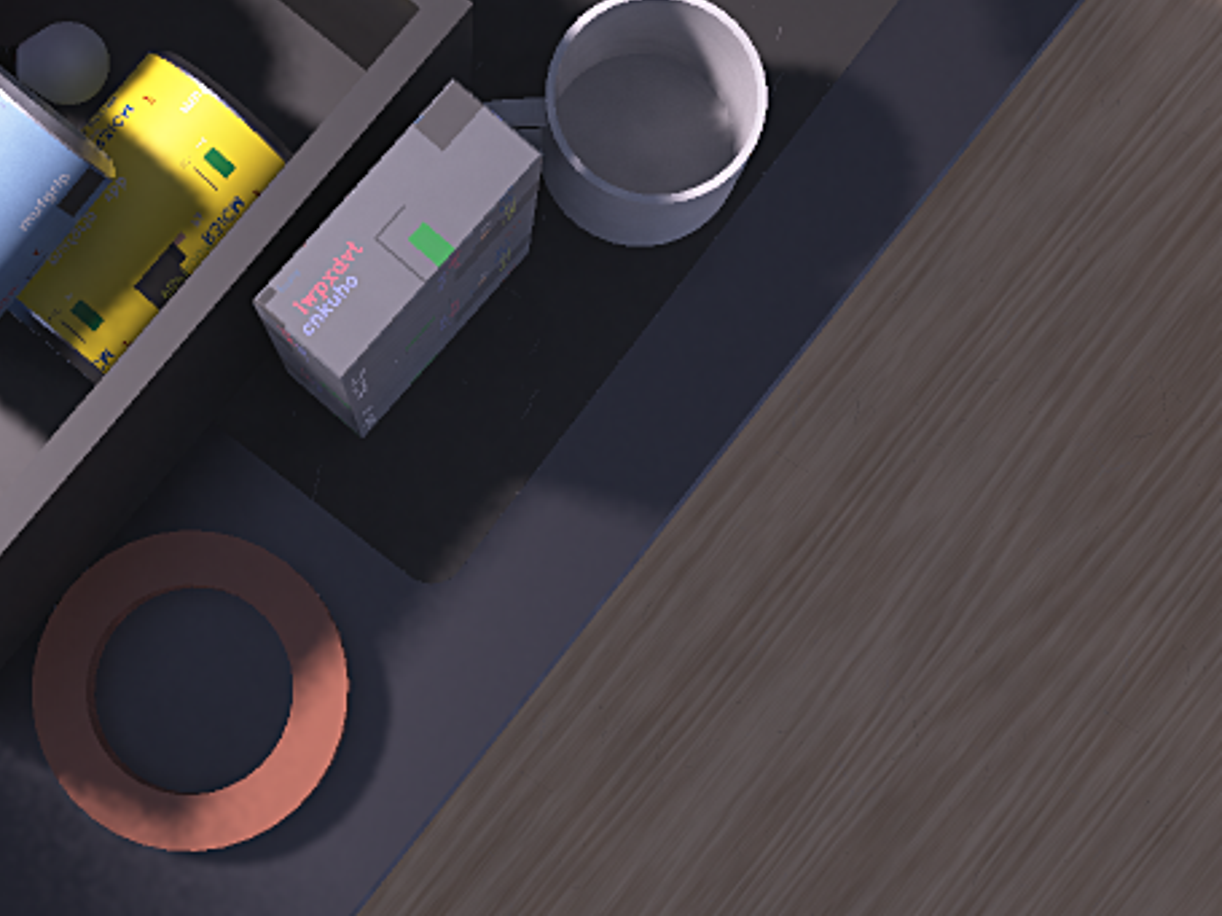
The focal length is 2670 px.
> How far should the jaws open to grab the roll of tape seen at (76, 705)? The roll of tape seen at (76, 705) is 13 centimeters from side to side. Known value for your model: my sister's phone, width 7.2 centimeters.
13 centimeters
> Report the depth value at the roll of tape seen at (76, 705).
110.4 centimeters
